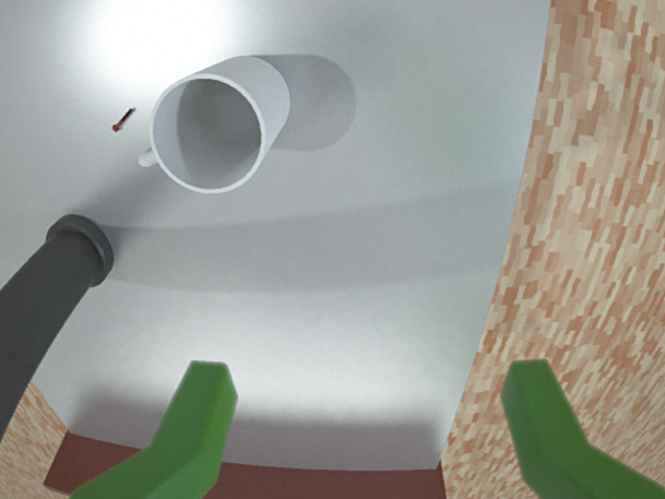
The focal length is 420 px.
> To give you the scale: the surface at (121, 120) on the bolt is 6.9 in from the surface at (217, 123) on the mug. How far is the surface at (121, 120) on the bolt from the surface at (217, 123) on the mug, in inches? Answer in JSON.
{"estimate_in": 6.9}
